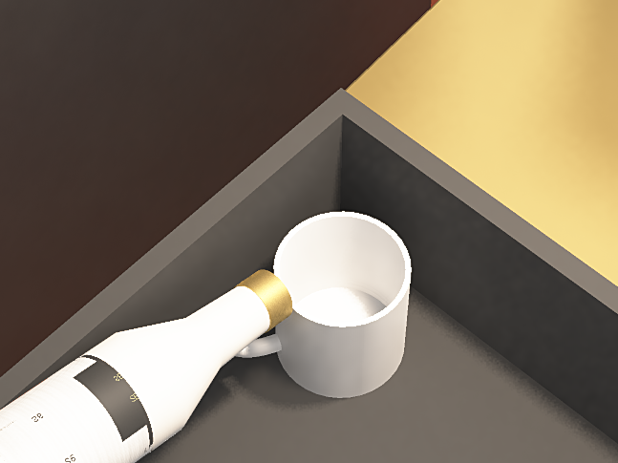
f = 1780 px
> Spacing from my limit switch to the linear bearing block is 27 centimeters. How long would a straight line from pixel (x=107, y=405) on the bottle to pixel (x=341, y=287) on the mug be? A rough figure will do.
23 centimeters
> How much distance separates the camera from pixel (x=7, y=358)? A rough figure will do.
135 centimeters
